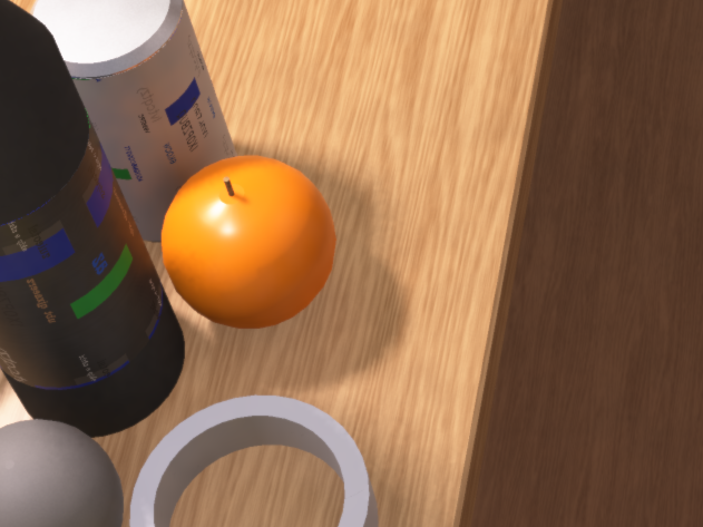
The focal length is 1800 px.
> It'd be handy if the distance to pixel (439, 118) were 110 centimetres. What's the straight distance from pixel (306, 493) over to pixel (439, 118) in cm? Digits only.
19.6
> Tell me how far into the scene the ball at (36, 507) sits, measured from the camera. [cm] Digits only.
67
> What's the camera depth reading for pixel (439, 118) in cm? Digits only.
82.6
